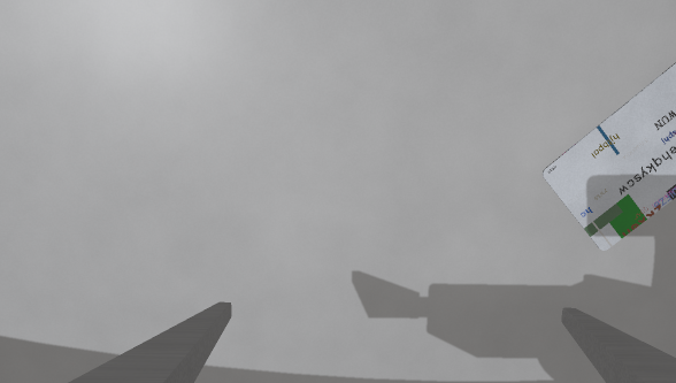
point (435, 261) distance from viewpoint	22.6 centimeters
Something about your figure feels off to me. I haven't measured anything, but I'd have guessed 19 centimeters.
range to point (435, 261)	22.6 centimeters
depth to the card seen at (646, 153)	20.9 centimeters
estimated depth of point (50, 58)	21.8 centimeters
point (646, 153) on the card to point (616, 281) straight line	6.6 centimeters
